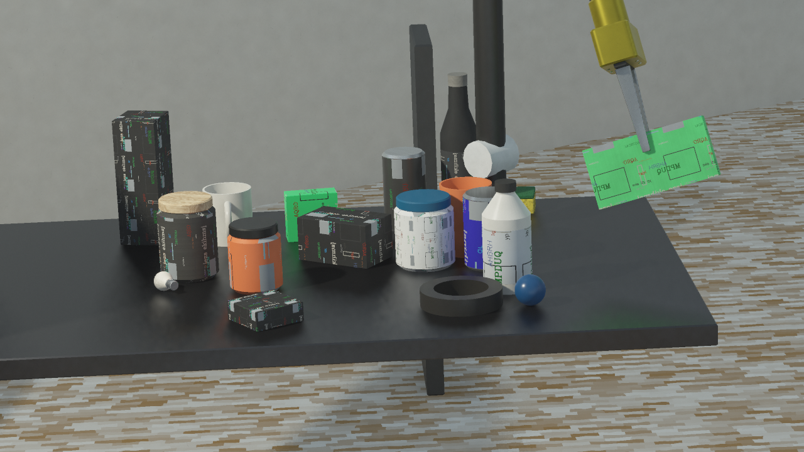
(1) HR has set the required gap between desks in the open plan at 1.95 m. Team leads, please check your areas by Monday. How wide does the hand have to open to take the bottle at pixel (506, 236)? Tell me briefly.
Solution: Measured across, the bottle at pixel (506, 236) comes to 0.07 m.
